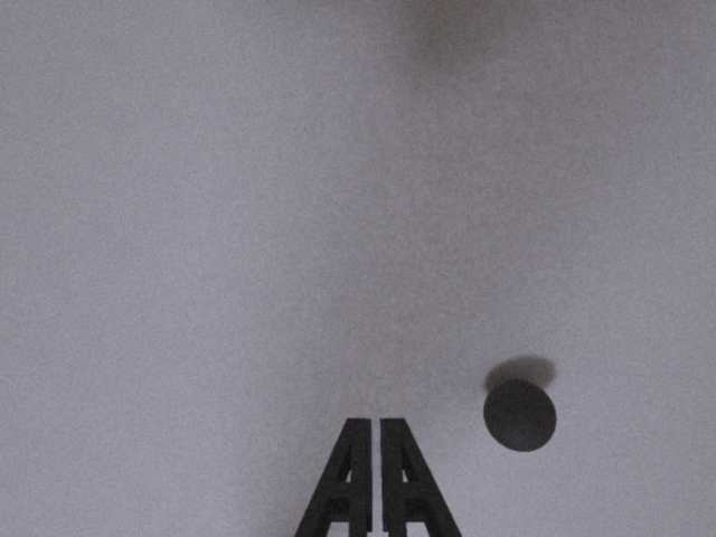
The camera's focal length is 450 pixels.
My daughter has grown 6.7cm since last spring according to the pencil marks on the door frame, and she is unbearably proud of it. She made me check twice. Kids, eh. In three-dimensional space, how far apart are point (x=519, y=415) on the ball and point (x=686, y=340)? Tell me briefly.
About 11.3cm.
